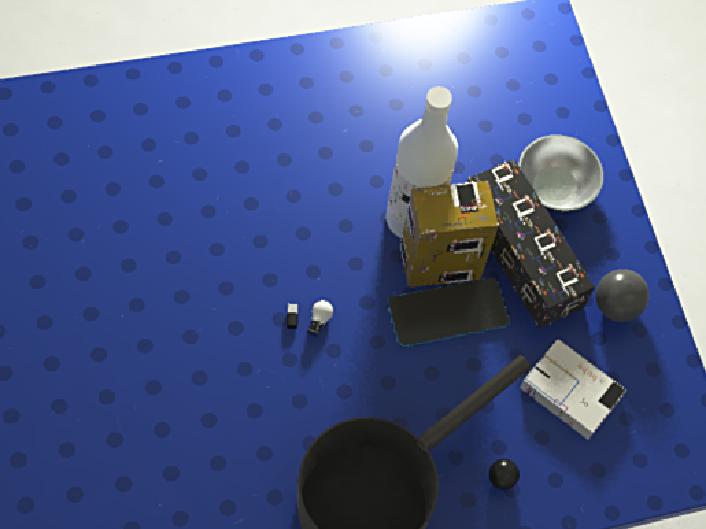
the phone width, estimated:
0.07m
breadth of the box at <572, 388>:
0.11m
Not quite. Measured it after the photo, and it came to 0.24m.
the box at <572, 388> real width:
0.24m
